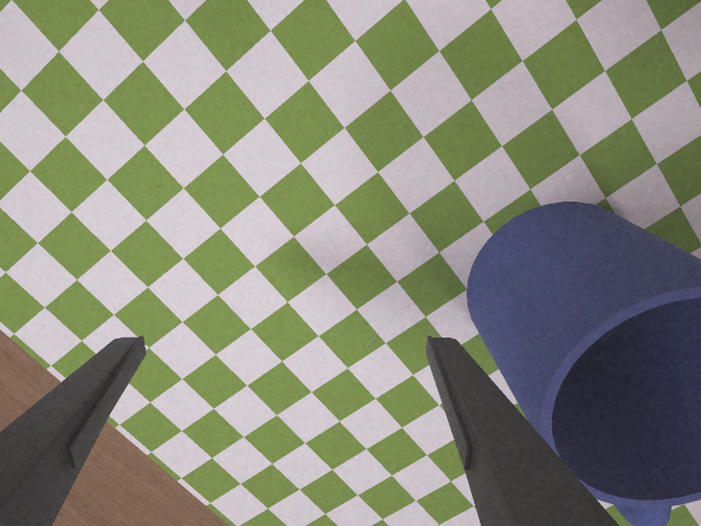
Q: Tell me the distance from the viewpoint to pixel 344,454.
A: 234 millimeters
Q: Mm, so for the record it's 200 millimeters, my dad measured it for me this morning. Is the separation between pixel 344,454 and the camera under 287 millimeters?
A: Yes
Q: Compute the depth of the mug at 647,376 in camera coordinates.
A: 158 millimeters
